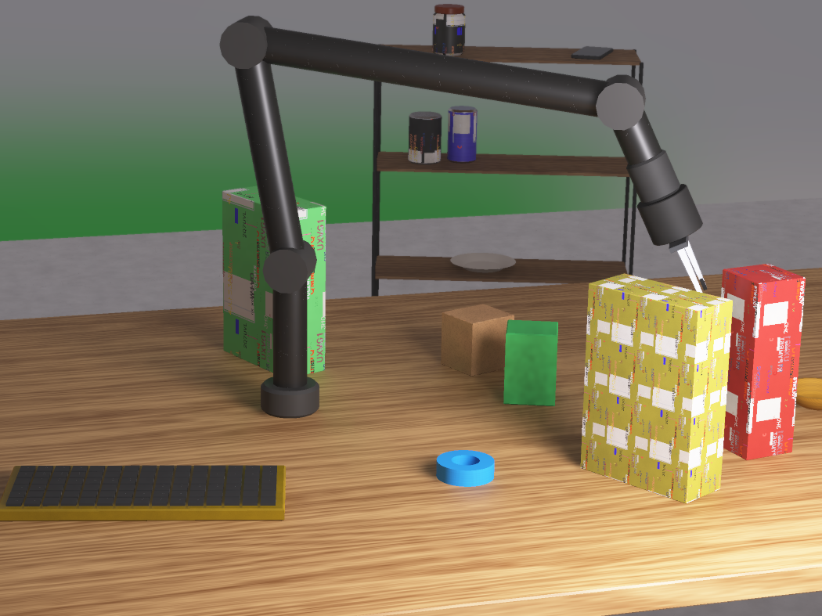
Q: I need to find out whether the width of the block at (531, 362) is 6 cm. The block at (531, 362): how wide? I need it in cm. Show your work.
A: Distance from the camera ≈ 237.3 cm
Endpoints: (505, 362), (556, 364)
Span in the image = sqrt((556 - 505)^2 + (364 - 362)^2) = 51 px
Focal length ≈ 1920 px
Physical span = distance from the camera * span in the image / focal length = 237.3 * 51 / 1920 = 6.3 cm
